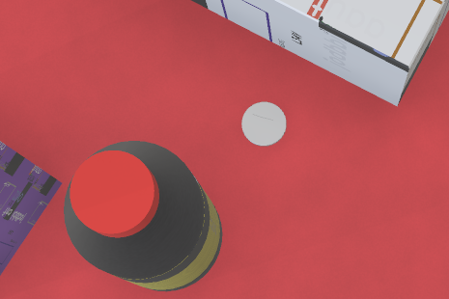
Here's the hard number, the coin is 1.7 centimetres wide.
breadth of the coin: 1.7 centimetres
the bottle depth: 32.1 centimetres
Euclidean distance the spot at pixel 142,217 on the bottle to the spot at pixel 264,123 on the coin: 12.9 centimetres
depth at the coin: 44.3 centimetres
